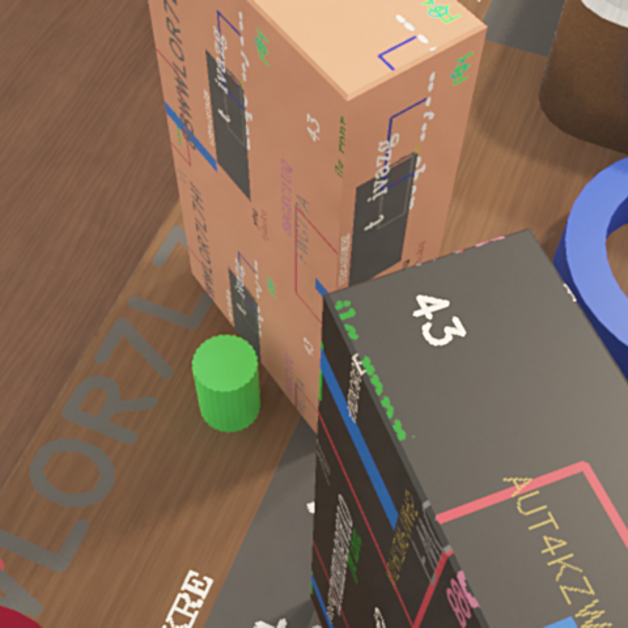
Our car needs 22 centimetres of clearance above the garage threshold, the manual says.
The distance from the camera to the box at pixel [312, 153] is 22.6 centimetres.
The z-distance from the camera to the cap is 32.2 centimetres.
